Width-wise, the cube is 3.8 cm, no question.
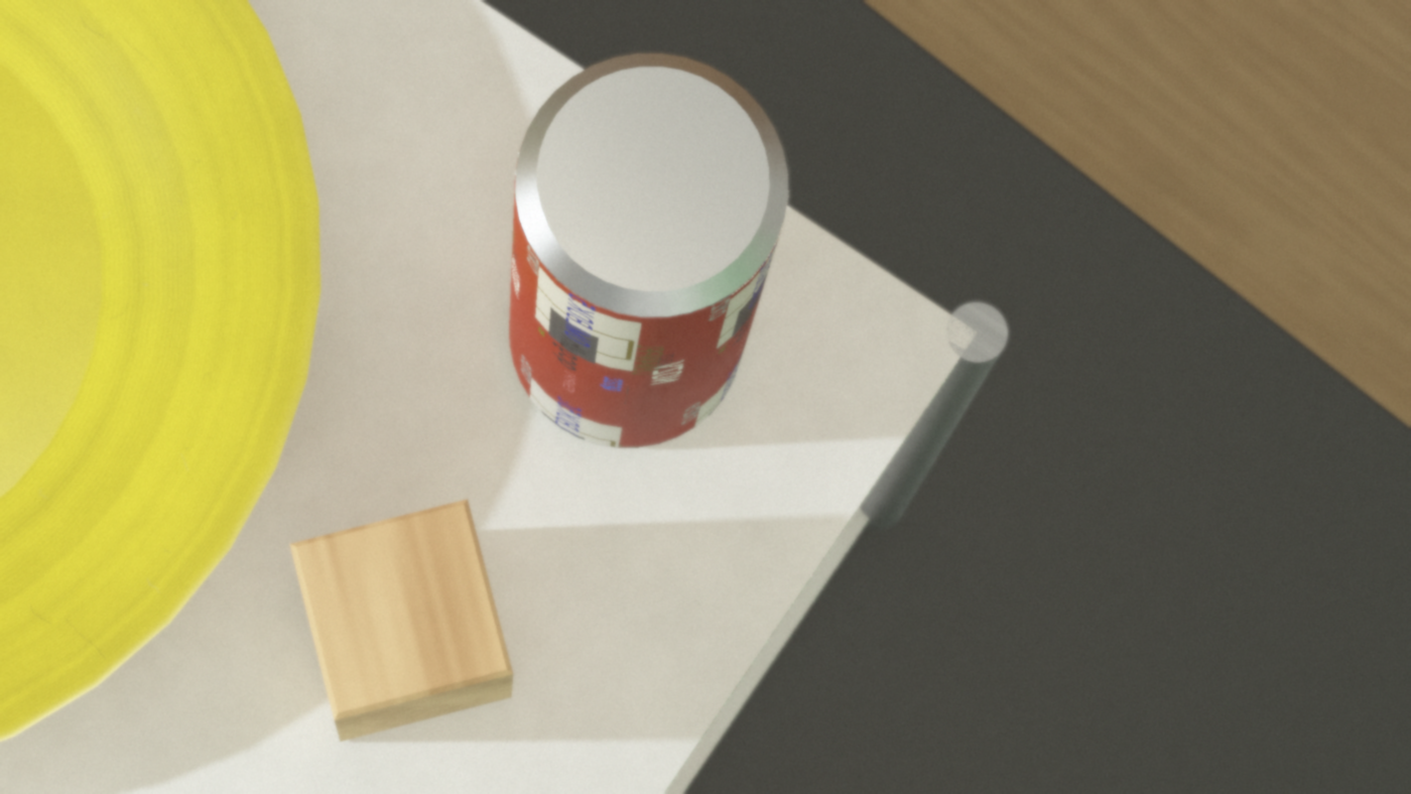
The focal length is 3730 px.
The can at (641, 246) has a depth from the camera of 70.1 cm.
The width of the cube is 3.8 cm.
